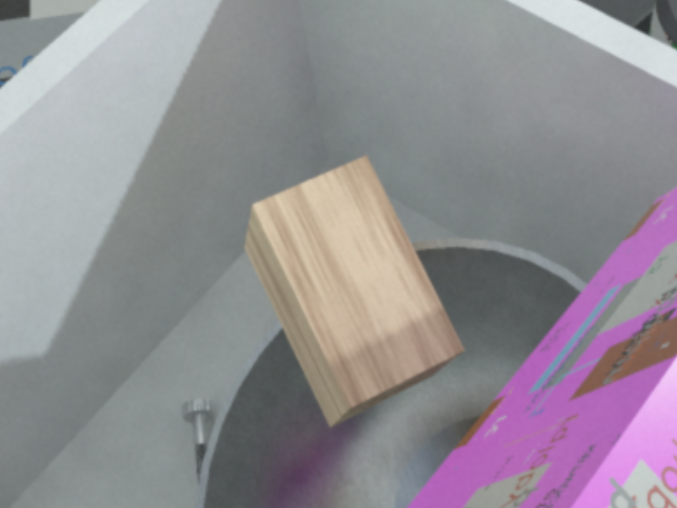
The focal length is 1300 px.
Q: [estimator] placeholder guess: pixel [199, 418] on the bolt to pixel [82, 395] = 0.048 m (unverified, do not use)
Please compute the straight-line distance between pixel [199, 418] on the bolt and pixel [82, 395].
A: 0.044 m.
